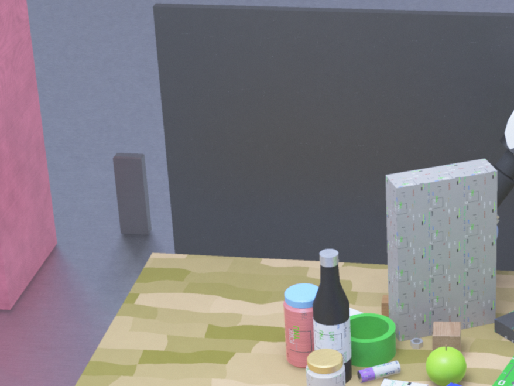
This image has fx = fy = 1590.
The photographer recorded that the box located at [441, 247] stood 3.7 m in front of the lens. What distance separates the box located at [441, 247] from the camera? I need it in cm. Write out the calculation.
Distance ≈ 370.0 cm (your figure)
There's nothing to calculate: the depth is 370.0 cm.
